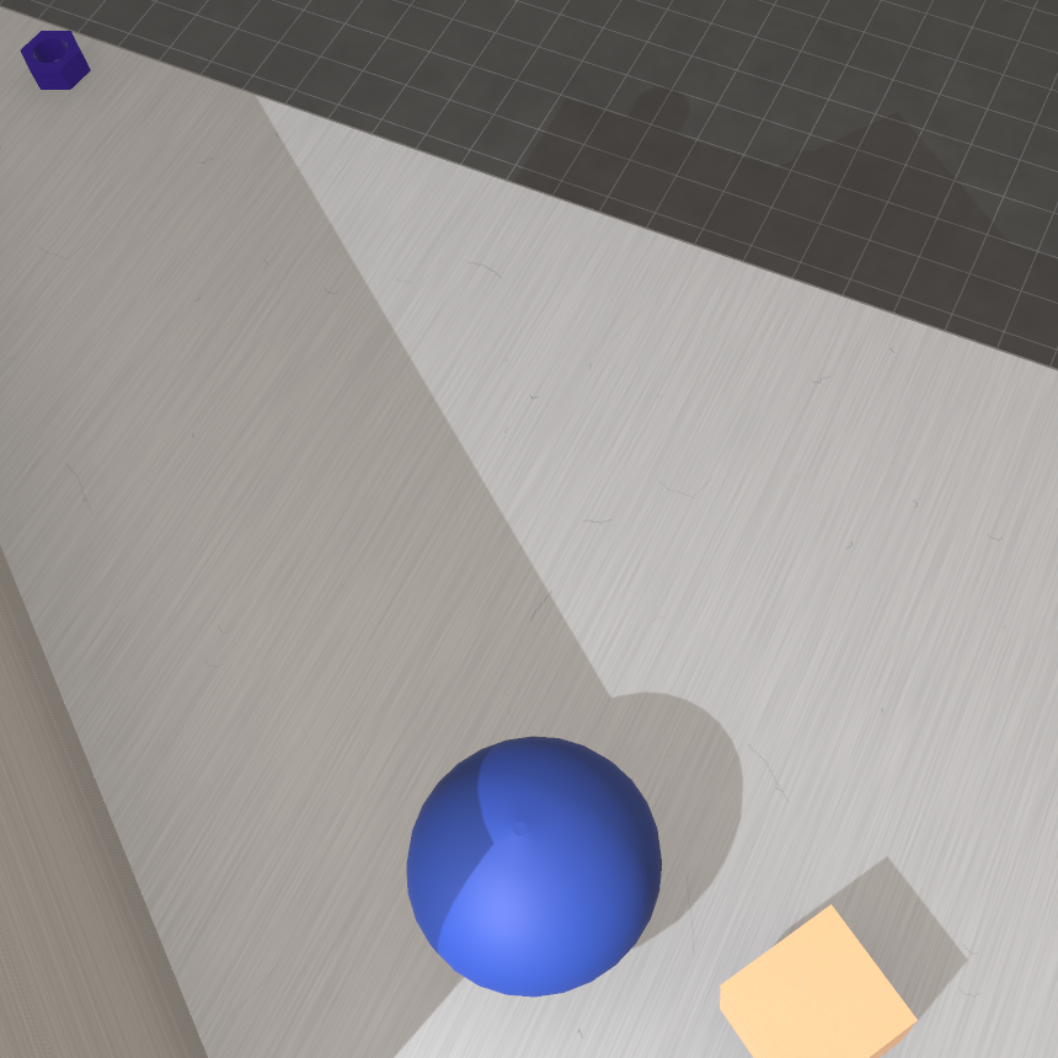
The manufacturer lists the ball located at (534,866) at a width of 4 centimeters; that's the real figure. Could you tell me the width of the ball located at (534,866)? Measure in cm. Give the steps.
Actual size ≈ 4.0 cm (as stated)
No estimate is needed, so the answer is 4.0 cm.
